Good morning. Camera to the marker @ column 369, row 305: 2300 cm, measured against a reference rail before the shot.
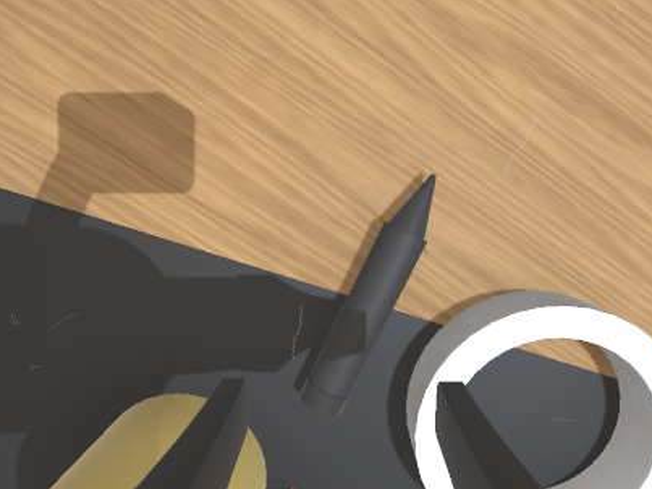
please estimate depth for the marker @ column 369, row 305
About 16.7 cm, going by the photo. Is 2300 cm a typo?
